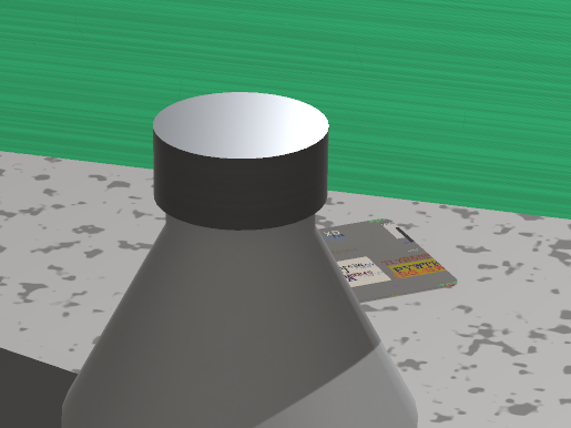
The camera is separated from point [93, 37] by 124 centimeters.
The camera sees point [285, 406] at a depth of 44 centimeters.
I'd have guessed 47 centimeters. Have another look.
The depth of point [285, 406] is 44 centimeters.
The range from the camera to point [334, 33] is 121 centimeters.
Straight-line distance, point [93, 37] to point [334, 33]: 12 centimeters.
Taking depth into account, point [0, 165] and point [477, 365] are 21 centimeters apart.
